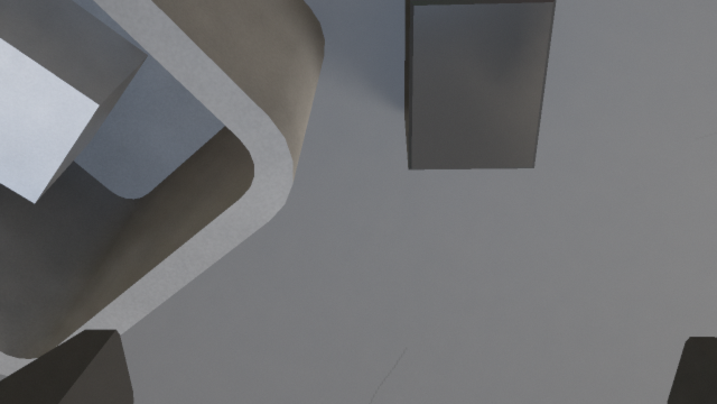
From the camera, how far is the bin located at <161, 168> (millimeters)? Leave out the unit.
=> 220
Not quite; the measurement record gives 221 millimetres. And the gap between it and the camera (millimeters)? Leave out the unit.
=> 221
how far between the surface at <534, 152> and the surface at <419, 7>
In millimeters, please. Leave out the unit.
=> 52
